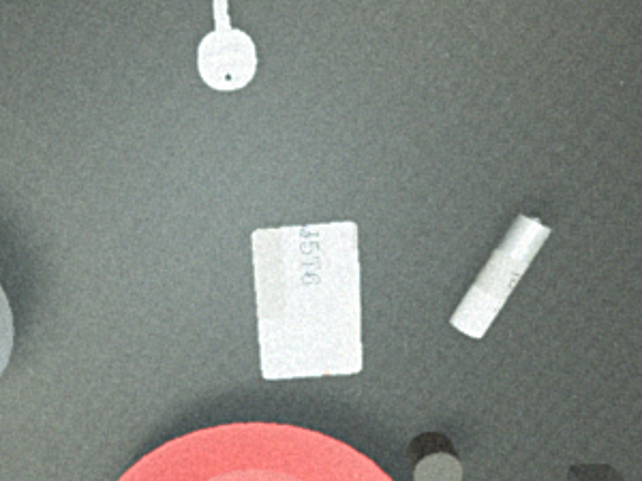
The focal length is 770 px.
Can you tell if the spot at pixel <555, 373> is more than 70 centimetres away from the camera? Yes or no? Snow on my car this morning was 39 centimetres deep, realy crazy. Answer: no
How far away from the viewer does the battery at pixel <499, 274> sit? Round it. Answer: around 40 centimetres
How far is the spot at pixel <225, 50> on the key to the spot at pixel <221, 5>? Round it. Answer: around 2 centimetres
